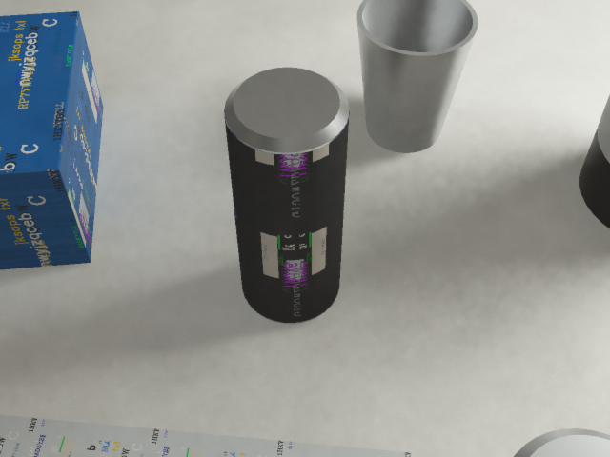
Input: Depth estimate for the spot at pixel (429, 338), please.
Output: About 423 millimeters.
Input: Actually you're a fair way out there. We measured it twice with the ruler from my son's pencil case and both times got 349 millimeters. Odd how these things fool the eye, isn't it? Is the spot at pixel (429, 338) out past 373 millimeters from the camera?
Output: No.
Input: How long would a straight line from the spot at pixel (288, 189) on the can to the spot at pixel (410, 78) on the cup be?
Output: About 119 millimeters.
